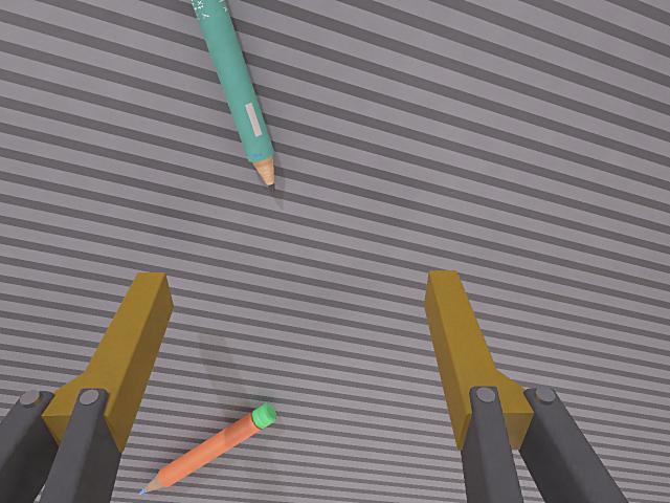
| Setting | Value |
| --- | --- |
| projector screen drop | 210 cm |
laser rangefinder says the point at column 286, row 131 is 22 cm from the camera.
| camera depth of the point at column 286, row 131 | 22 cm |
